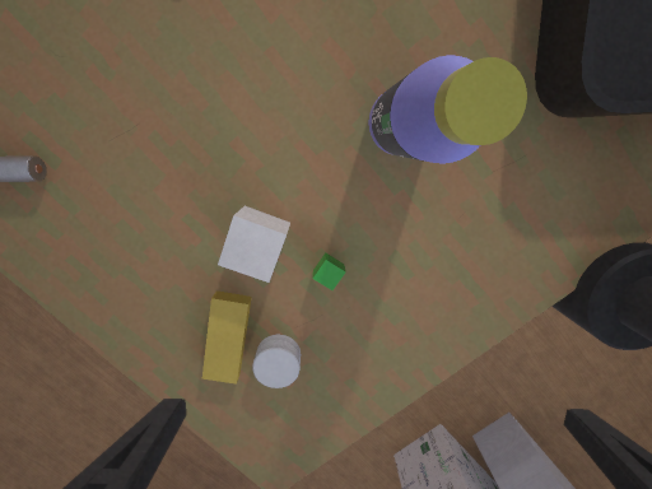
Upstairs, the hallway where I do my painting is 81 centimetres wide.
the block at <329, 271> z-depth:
28 centimetres.
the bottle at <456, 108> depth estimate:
13 centimetres.
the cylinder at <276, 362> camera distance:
29 centimetres.
